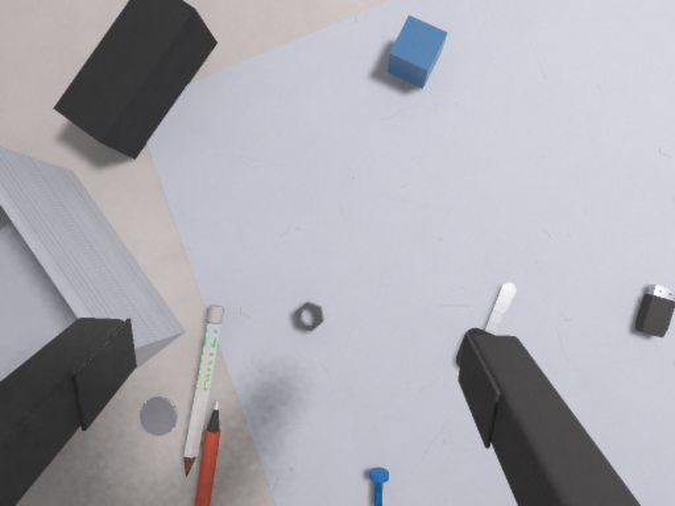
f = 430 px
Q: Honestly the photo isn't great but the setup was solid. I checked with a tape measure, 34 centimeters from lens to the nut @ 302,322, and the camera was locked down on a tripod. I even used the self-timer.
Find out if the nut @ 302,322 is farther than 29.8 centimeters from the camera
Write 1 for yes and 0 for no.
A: 1
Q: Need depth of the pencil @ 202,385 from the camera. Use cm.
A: The depth is 34.2 centimeters.
